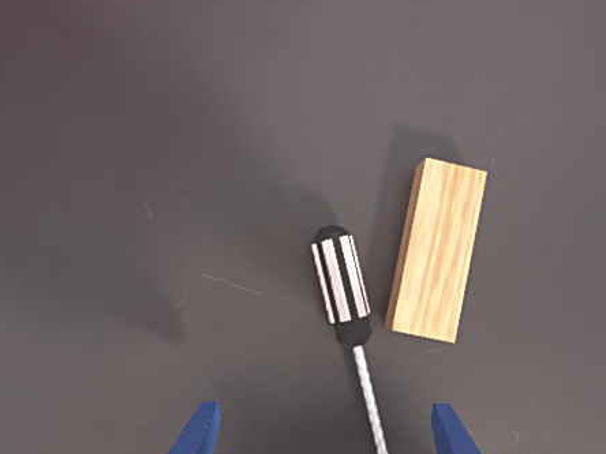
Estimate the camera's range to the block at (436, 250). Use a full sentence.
The distance between the lens and the block at (436, 250) is 16.3 cm.
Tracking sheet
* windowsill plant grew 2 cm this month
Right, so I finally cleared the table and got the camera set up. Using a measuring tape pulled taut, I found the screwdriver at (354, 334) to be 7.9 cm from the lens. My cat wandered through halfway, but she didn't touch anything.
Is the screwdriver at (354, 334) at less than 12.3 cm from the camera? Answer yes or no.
yes
